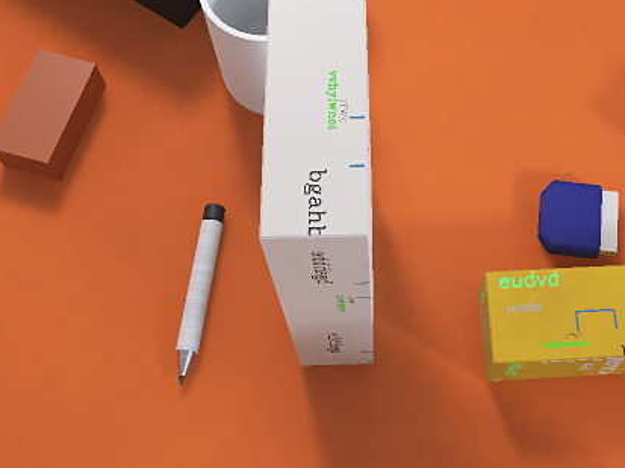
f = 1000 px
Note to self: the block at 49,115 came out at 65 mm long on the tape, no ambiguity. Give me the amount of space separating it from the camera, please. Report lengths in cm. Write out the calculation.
Actual size = 6.5 cm (as stated)
Endpoints: (21, 171), (74, 60)
Size in the image = √((74 - 21)² + (171 - 60)²) = 123 px
Distance from the camera = focal length · actual size / size in the image = 1000 · 6.5 / 123 = 52.8 cm
